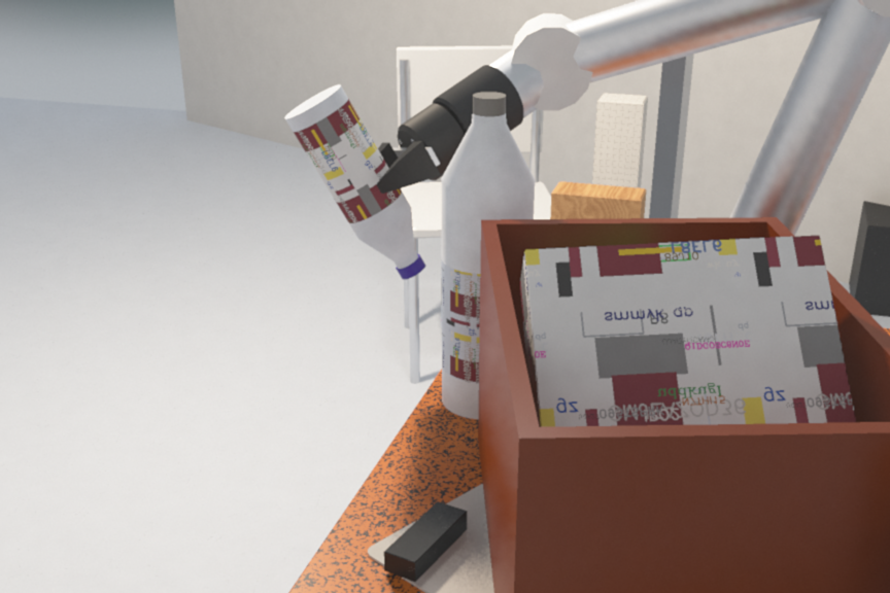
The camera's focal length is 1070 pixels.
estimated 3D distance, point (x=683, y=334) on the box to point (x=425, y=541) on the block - 26.9cm.
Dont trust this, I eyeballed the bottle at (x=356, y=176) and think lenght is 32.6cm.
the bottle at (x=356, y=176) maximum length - 21.4cm.
